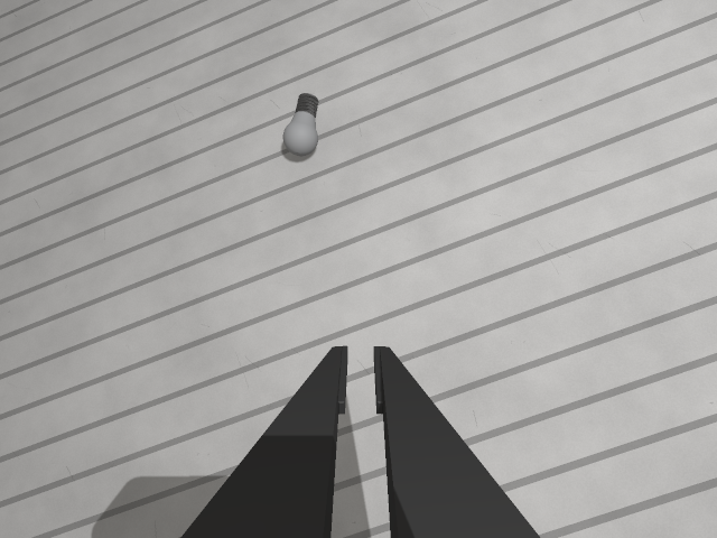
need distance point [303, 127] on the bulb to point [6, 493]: about 290 mm
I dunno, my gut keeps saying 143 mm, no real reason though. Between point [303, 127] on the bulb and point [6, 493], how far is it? about 290 mm
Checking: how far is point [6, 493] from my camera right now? about 254 mm
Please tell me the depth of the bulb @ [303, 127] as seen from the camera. about 256 mm
